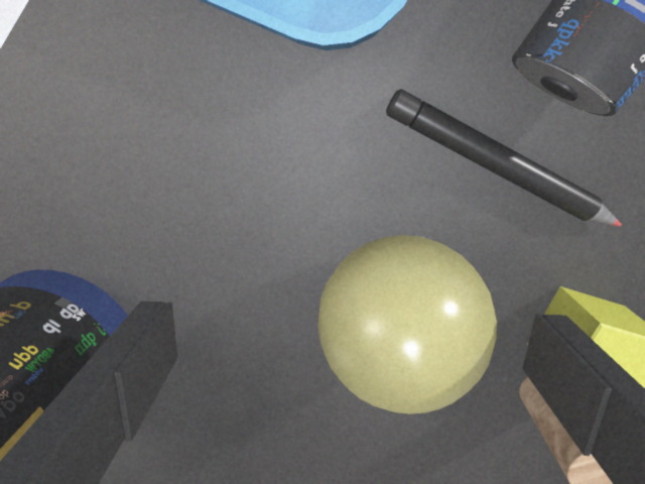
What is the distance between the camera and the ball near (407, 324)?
about 0.109 m
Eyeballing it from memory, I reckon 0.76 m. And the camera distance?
about 0.109 m
